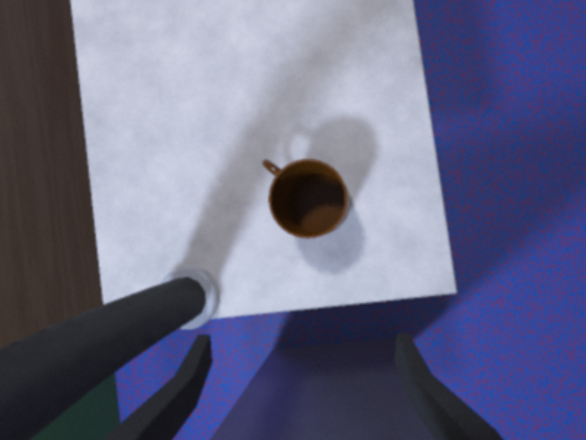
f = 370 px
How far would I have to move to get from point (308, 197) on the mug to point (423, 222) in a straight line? Approximately 16.5 centimeters
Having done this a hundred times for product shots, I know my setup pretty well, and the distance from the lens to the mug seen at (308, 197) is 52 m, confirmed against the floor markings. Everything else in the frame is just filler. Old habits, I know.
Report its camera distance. Roughly 52.5 centimeters. The 52 m figure must have the wrong number or unit.
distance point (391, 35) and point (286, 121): Approximately 19.2 centimeters
